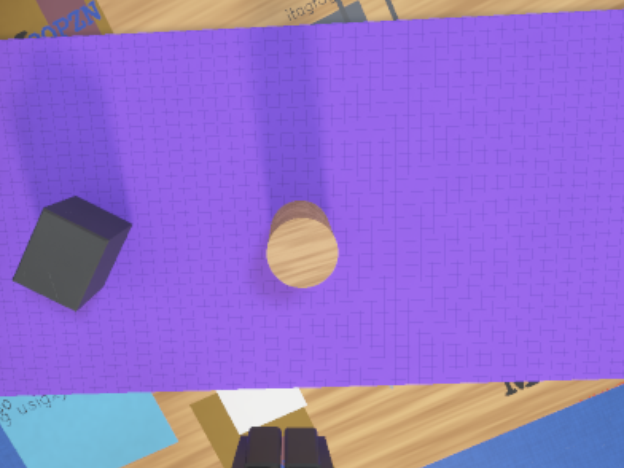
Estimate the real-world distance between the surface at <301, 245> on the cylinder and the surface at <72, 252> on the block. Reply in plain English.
0.138 m or so.

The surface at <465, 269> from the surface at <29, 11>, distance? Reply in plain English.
Just about 0.337 m.

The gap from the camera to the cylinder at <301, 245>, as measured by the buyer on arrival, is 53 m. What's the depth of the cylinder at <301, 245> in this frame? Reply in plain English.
I think there's been a mix-up: it looks like 0.367 m, not 53 m.

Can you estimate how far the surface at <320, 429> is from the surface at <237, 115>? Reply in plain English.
I'd say 0.233 m.

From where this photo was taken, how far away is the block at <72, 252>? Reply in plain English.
Roughly 0.379 m from the viewpoint.

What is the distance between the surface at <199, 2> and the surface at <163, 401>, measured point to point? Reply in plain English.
About 0.278 m.

